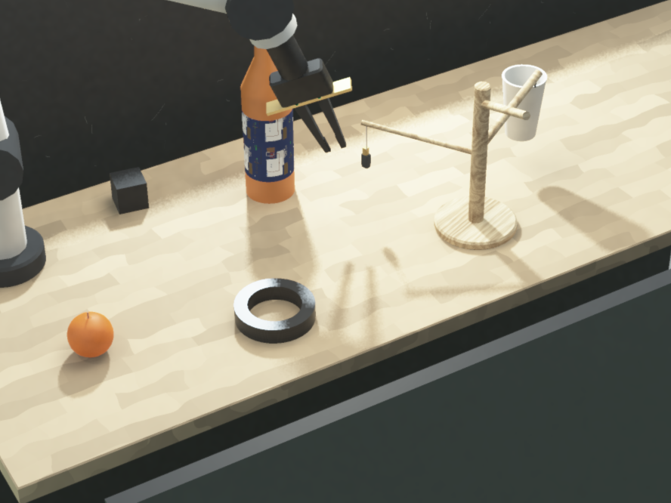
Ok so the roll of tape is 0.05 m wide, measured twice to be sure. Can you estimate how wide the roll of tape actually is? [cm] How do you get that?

True size ≈ 5.0 cm (from the question)
So the width is 5.0 cm.
